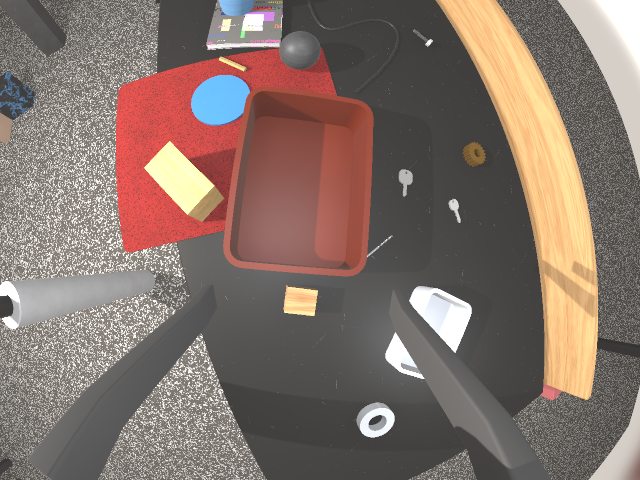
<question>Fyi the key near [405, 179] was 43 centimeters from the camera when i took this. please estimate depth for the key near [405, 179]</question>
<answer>43 centimeters.</answer>
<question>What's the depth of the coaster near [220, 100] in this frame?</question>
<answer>38 centimeters.</answer>
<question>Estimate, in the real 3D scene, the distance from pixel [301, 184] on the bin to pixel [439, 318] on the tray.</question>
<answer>31 centimeters.</answer>
